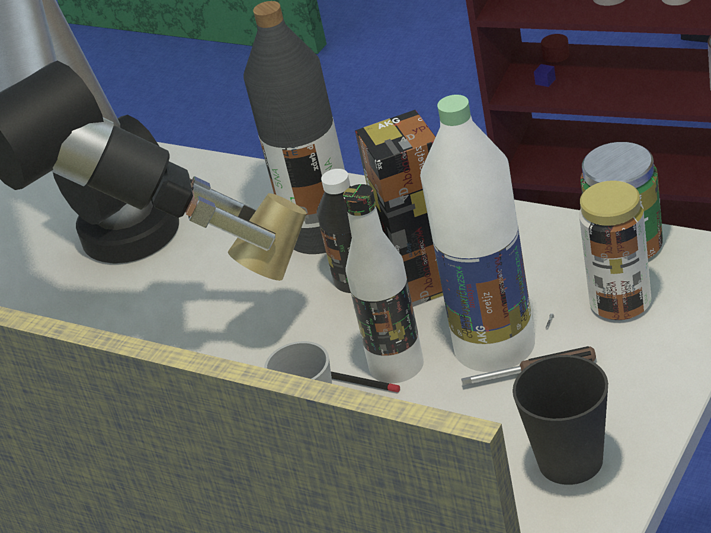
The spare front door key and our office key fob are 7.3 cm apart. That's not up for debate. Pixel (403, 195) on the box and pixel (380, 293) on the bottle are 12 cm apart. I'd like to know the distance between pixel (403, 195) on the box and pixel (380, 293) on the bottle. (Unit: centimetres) 12 cm
